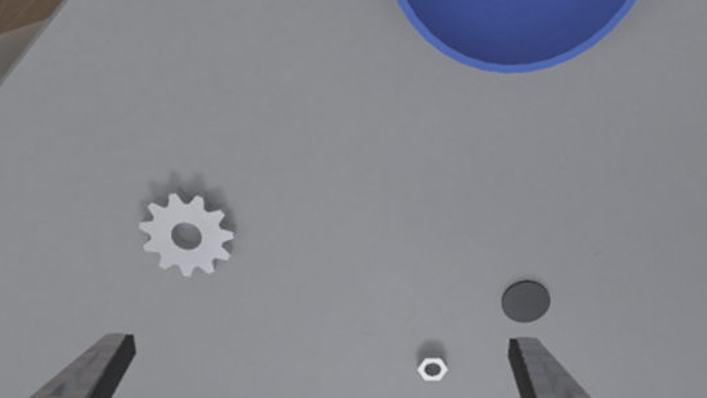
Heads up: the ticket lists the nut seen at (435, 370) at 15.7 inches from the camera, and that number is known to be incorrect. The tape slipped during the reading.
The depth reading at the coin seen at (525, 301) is 12 inches.
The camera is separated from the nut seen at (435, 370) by 12.7 inches.
